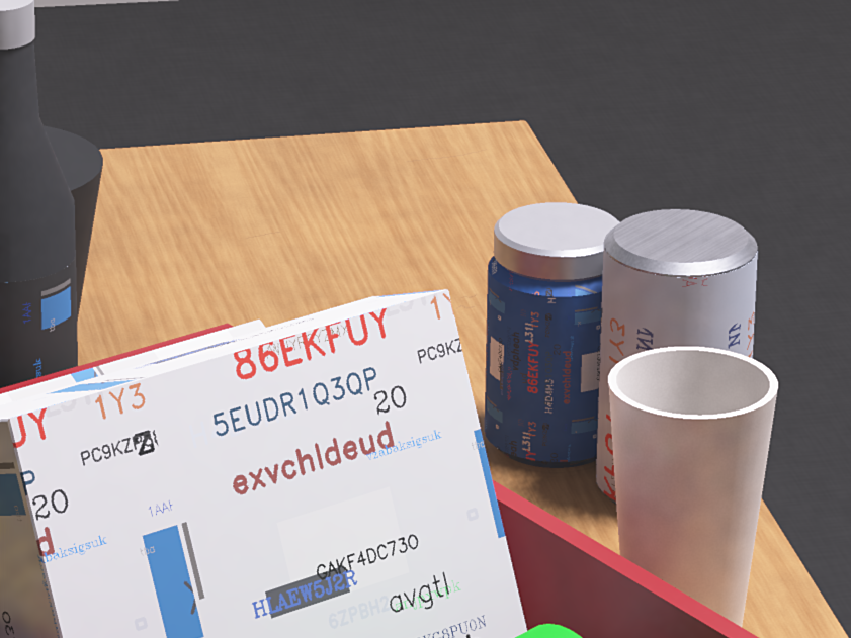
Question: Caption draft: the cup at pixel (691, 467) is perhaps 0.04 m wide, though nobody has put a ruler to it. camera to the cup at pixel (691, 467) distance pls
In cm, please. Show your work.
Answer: Physical span ≈ 6.0 cm
Edges: (614, 470), (761, 492)
Span in pixels = √((761 - 614)² + (492 - 470)²) = 149 px
Focal length ≈ 4590 px
Depth = focal length · physical span / span in pixels = 4590 · 6.0 / 149 = 184.8 cm
